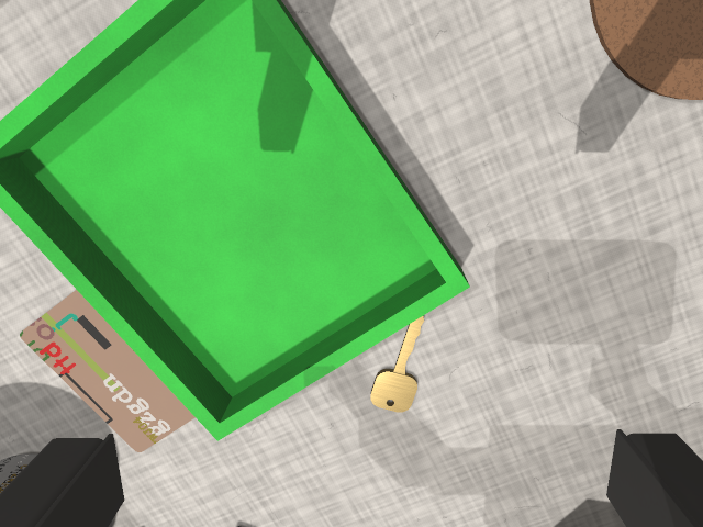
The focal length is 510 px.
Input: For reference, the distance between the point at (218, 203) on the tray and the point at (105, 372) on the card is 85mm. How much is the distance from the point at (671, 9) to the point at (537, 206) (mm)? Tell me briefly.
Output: 69mm
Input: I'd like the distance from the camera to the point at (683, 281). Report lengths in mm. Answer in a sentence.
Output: The depth is 177mm.
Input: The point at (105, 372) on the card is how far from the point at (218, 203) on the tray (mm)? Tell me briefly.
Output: 85mm, going by the figure you gave.
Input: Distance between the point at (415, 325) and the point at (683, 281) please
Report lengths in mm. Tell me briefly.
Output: Straight line: 97mm.
